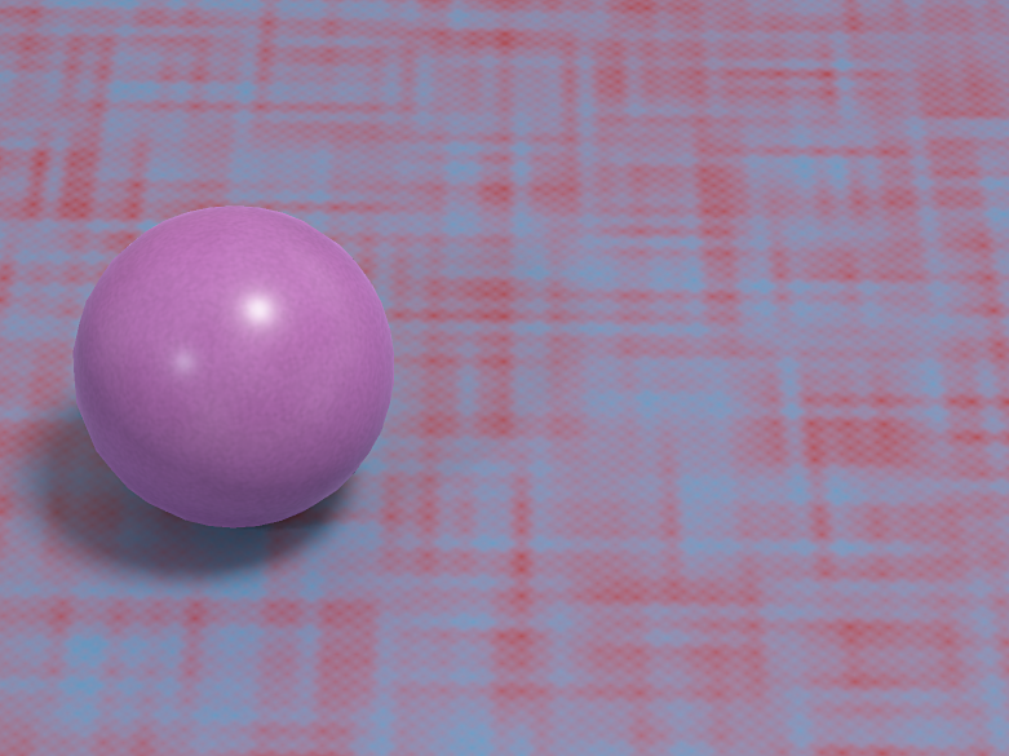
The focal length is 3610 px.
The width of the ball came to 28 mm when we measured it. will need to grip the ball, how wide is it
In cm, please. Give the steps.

Physical span ≈ 2.8 cm (given)
So the width is 2.8 cm.
